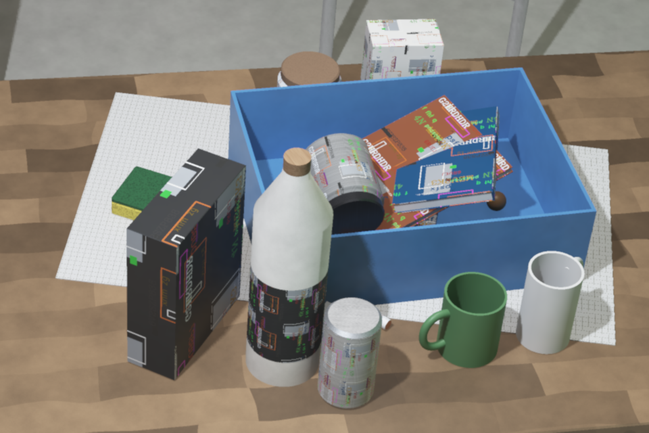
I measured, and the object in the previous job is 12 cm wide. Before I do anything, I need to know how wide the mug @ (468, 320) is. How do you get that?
Depth: about 203.9 cm
Edges: (442, 304), (499, 334)
Apparent size = sqrt((499 - 442)^2 + (334 - 304)^2) = 64 px
Focal length: about 1730 px
Real size = depth * apparent size / focal length = 203.9 * 64 / 1730 = 7.5 cm
